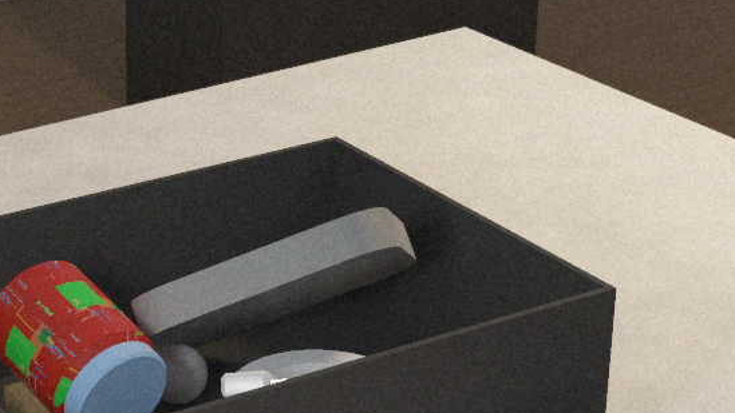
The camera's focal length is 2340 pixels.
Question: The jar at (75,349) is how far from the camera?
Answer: 1.41 meters.

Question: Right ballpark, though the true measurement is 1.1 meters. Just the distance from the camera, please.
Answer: 1.1 meters.

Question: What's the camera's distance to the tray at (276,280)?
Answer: 1.14 meters.

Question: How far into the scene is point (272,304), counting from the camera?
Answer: 1.19 meters.

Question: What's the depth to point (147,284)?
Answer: 1.26 meters.

